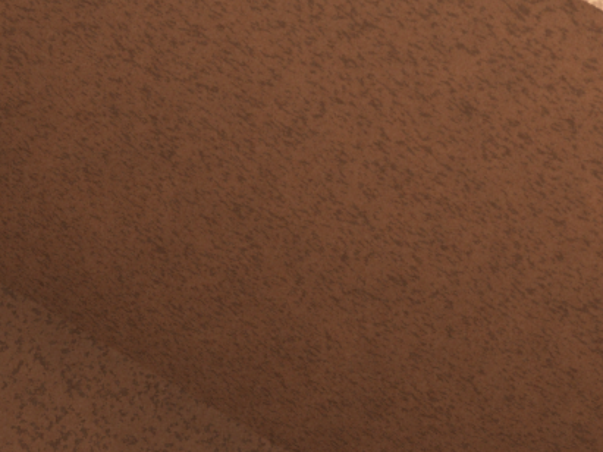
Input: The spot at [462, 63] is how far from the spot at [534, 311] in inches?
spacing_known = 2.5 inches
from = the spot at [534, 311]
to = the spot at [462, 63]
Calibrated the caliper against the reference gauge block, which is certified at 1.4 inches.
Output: 2.5 inches
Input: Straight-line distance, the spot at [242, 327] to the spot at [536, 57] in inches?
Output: 6.1 inches
